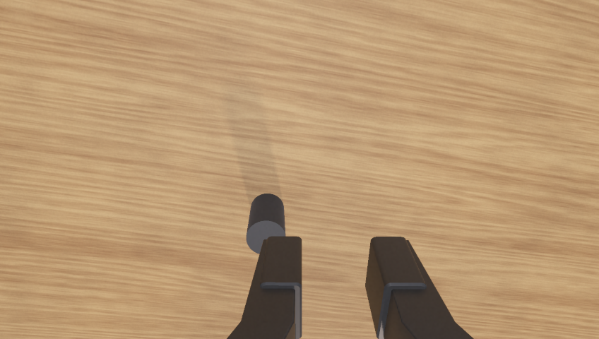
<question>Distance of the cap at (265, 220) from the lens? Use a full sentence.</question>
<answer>Measured from the camera, the cap at (265, 220) is 0.146 m away.</answer>
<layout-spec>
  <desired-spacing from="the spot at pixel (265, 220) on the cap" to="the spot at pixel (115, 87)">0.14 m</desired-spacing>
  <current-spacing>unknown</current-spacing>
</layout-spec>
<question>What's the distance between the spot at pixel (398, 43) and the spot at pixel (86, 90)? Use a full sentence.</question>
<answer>In the real scene, the spot at pixel (398, 43) and the spot at pixel (86, 90) are separated by 0.148 m, point to point.</answer>
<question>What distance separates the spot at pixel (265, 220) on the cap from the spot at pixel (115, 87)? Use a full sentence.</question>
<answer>Measured point to point, the spot at pixel (265, 220) on the cap and the spot at pixel (115, 87) are 0.094 m apart.</answer>
